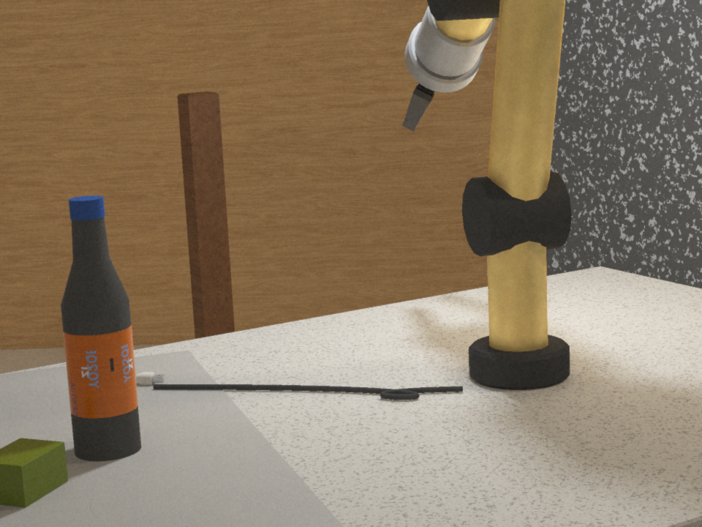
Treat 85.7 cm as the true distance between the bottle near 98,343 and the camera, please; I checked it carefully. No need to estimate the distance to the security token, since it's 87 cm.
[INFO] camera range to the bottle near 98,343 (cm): 85.7
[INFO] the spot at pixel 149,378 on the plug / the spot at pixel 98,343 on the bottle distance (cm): 19
